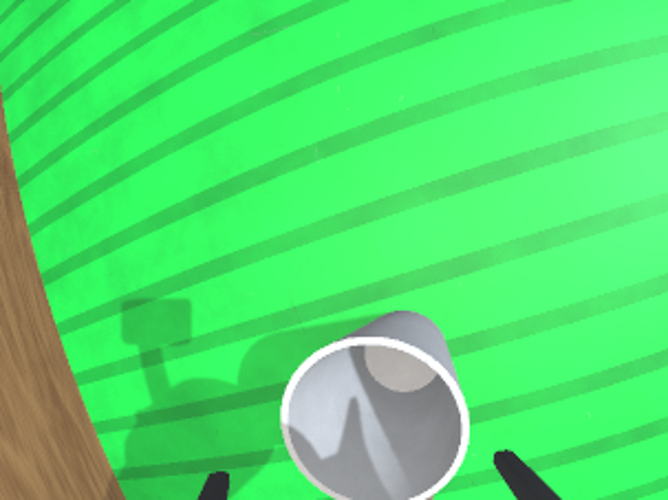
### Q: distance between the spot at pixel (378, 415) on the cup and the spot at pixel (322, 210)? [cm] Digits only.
12.4

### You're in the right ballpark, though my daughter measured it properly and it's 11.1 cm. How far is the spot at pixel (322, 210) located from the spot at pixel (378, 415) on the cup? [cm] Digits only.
11.1

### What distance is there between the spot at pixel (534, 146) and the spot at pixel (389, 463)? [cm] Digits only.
16.9

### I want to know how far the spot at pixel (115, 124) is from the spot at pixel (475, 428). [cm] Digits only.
29.3

